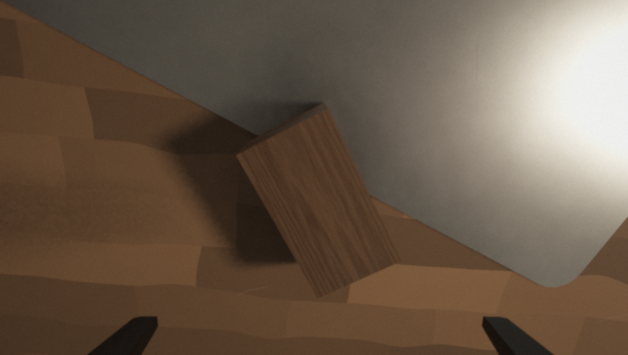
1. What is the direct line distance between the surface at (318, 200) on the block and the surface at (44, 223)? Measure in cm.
16.1 cm
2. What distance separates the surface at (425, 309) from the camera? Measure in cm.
22.8 cm
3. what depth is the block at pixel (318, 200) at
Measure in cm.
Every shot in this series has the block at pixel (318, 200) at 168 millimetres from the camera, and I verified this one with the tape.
16.8 cm
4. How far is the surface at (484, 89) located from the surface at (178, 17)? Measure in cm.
15.9 cm
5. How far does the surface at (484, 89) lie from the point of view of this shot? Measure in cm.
19.1 cm
